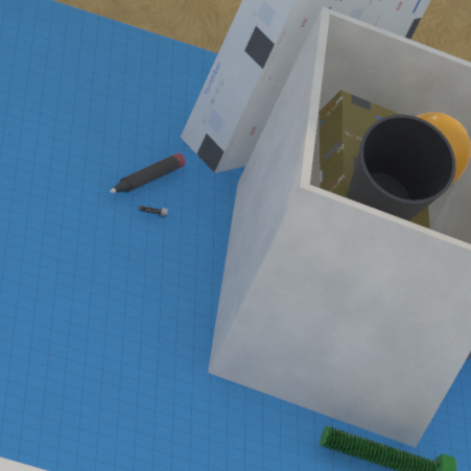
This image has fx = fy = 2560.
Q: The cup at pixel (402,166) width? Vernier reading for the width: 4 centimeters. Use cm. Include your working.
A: Real span ≈ 4.0 cm, as given
So the width is 4.0 cm.
